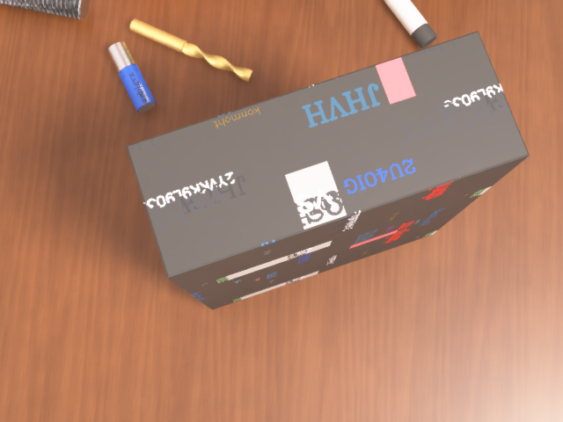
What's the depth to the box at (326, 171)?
around 32.8 centimetres

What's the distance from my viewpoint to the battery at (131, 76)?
around 54.7 centimetres

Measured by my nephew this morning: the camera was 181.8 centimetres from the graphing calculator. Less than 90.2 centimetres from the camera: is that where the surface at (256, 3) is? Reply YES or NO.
YES

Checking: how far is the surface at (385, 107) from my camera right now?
around 33.3 centimetres

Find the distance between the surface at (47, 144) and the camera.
around 55.3 centimetres

